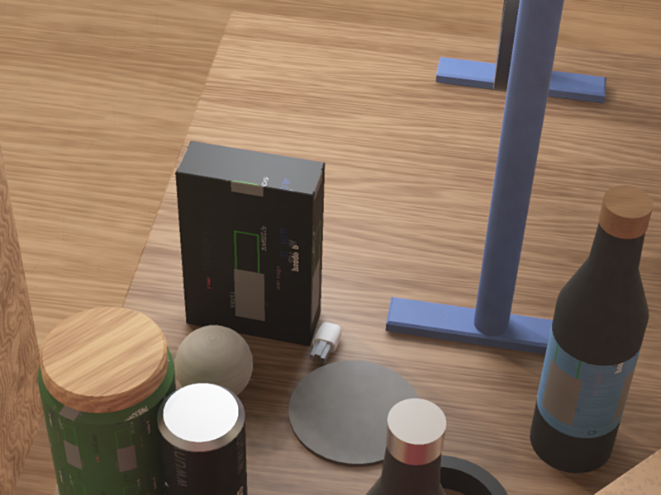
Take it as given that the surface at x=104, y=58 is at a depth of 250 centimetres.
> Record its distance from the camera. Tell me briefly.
You said it's 250 centimetres.
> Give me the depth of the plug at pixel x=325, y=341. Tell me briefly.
102.5 centimetres.
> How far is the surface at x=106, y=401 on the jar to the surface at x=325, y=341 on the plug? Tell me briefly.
It comes to 25.9 centimetres.
